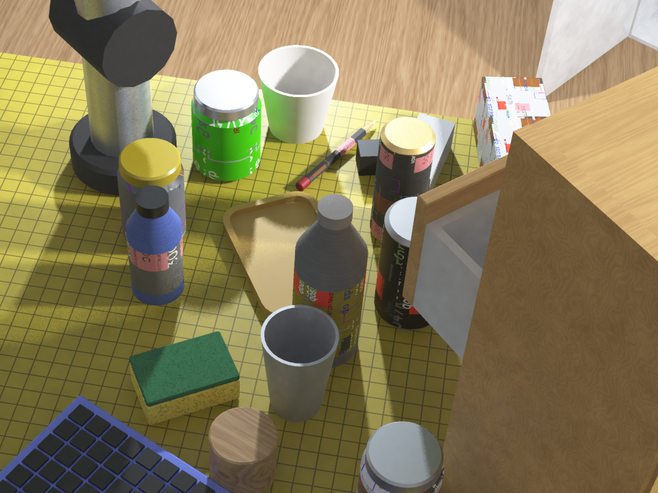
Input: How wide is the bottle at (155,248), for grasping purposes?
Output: 2 in
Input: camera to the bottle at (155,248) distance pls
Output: 44.9 in
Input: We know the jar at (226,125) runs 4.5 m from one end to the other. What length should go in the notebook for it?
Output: I think there's been a mix-up: it looks like 4.5 in, not 4.5 m.
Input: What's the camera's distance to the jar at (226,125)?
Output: 49.4 in
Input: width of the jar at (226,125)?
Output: 2.7 in
